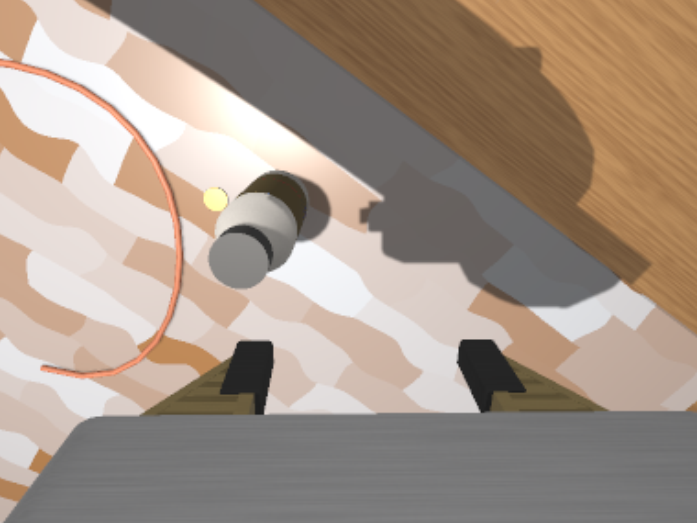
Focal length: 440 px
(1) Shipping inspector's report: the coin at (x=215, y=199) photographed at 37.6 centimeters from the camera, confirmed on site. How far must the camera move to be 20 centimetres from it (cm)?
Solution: 17.6 centimetres.
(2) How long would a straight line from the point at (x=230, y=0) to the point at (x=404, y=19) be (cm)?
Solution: About 71.2 centimetres.
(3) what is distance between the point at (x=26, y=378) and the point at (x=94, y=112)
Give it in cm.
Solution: About 28.8 centimetres.
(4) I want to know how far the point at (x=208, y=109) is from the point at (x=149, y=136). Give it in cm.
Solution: About 5.5 centimetres.
